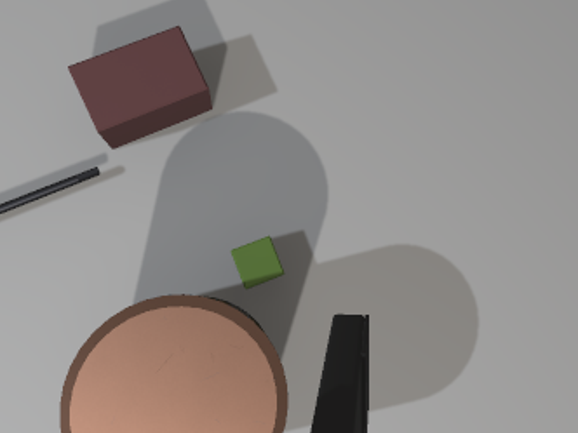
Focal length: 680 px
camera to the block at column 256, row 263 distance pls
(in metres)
Roughly 0.33 m
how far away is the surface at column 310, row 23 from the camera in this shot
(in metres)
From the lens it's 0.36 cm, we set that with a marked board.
That 0.36 cm doesn't fit this picture. I'd estimate 0.36 m.
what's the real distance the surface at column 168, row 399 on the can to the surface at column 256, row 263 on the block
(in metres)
Roughly 0.11 m
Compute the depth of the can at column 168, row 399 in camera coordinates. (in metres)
Roughly 0.23 m
